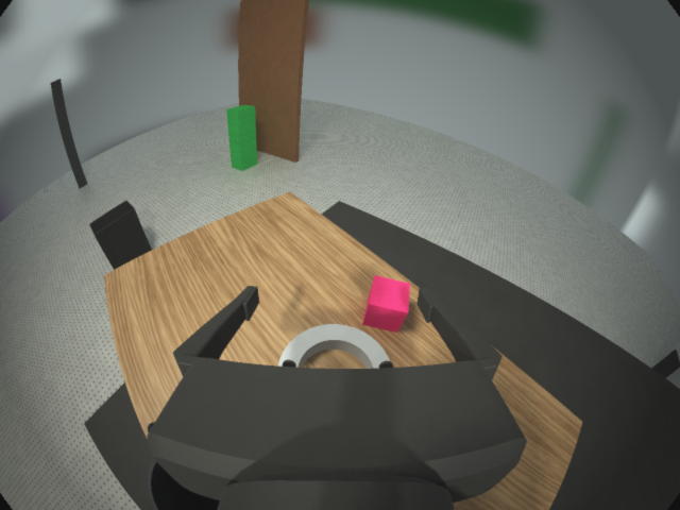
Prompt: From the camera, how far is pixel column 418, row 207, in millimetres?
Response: 1893 mm

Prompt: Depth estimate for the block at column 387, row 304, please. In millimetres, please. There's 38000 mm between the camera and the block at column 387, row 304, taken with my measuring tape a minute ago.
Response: Roughly 277 mm. The 38000 mm figure must have the wrong number or unit.

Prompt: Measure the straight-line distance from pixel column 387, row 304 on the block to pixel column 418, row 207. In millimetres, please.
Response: 1756 mm

